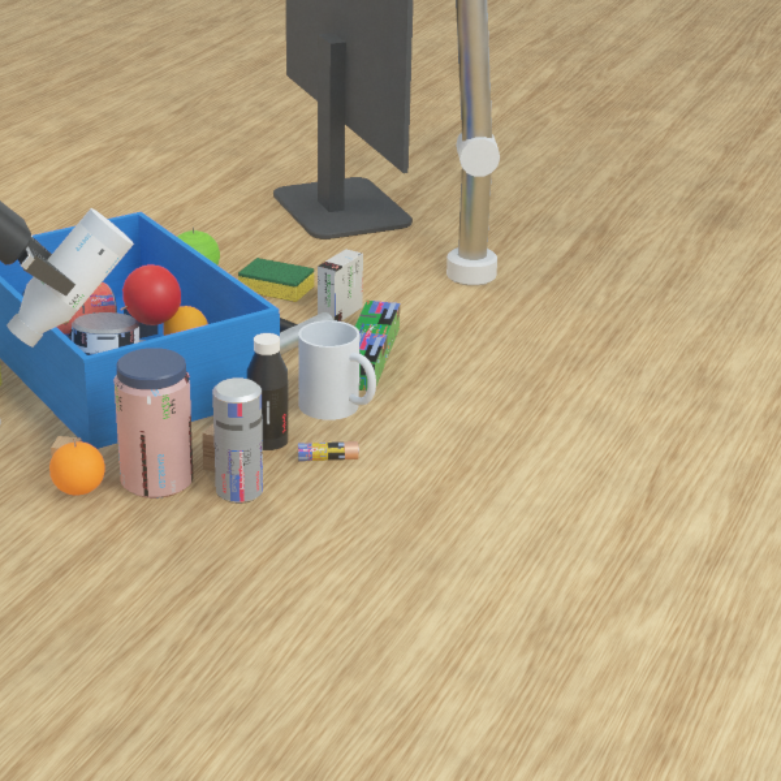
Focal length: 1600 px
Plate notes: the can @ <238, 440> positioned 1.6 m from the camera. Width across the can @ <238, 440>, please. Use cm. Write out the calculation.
Depth: about 160.0 cm, as given
Edges: (215, 441), (262, 440)
Span in pixels = sqrt((262 - 215)^2 + (441 - 440)^2) = 47 px
True span = depth * span in pixels / focal length = 160.0 * 47 / 1600 = 4.7 cm
